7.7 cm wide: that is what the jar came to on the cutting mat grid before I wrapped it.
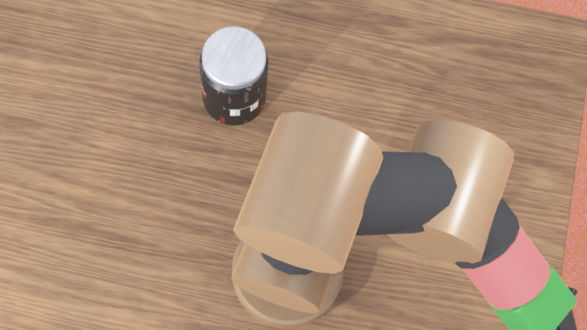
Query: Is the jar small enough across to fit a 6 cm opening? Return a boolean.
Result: False
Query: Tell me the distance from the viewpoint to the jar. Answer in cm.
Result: Depth: 118.8 cm.
